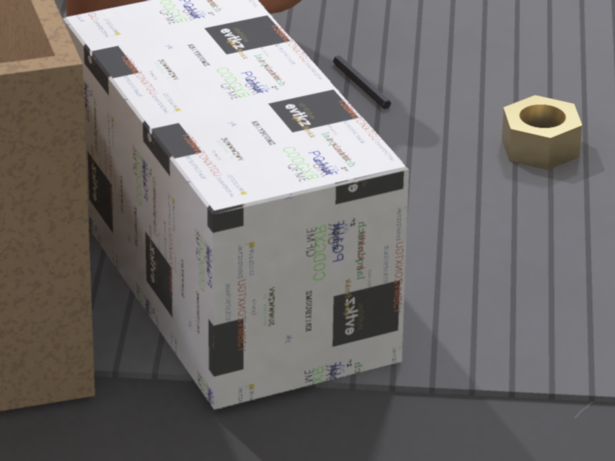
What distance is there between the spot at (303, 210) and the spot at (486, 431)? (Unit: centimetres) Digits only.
9.2
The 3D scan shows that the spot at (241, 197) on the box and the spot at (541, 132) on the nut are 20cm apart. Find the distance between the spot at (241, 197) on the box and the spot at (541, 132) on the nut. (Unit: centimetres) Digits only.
20
